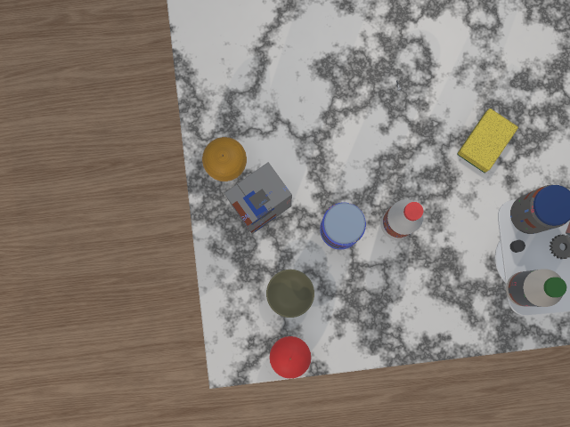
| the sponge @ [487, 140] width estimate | 7 centimeters |
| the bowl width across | 9 centimeters |
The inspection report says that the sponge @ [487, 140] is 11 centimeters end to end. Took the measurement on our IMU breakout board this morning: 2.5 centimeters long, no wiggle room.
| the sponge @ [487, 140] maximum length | 11 centimeters |
